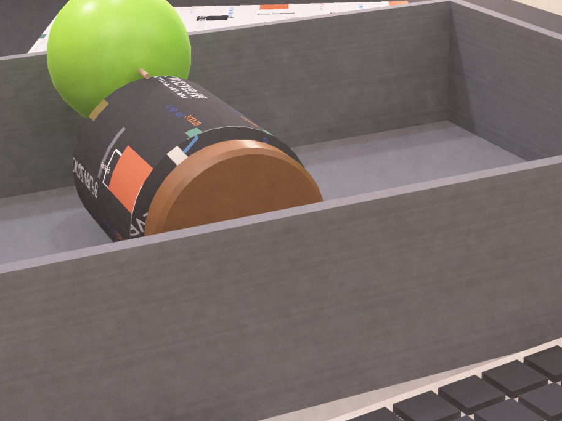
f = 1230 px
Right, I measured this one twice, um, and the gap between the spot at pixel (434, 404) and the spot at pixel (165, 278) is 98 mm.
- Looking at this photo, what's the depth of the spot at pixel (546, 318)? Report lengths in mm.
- Roughly 473 mm.
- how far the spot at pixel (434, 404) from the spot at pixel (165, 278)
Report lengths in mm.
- 98 mm.
